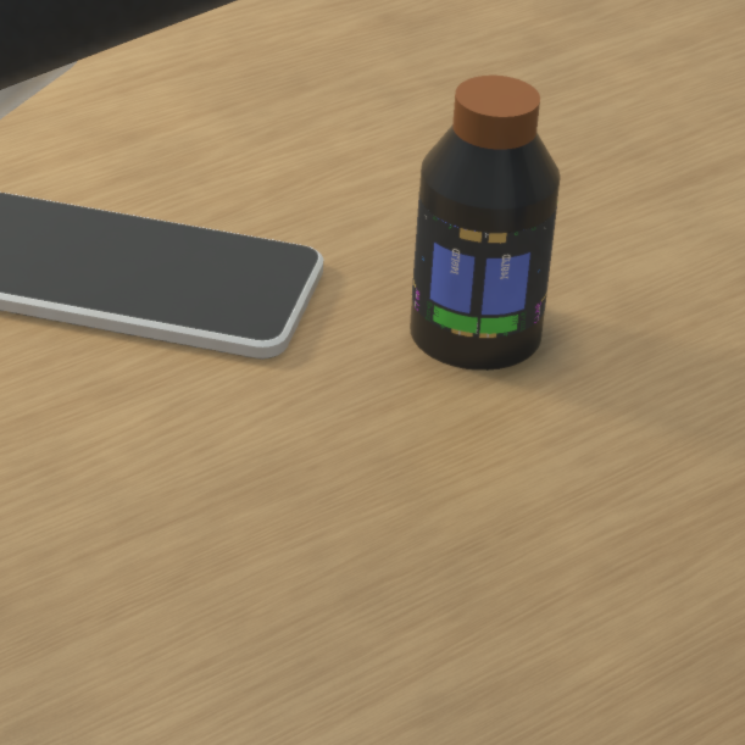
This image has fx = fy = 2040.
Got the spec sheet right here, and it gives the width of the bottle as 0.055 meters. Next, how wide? 0.055 meters
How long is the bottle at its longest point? 0.121 meters
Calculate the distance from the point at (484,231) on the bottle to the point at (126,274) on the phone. 0.165 meters
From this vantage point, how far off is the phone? 0.873 meters
